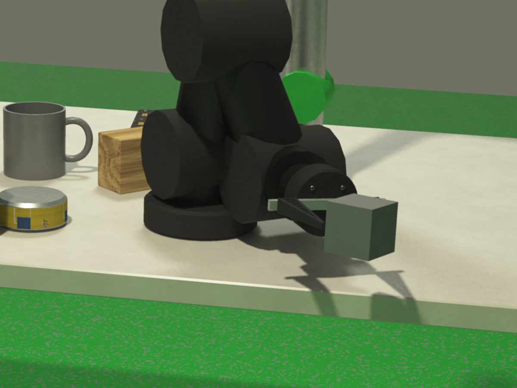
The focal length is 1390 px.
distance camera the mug approx. 1.83 m
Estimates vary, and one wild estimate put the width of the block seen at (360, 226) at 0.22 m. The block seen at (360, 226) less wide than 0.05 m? no
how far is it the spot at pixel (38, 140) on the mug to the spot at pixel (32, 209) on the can approx. 0.24 m
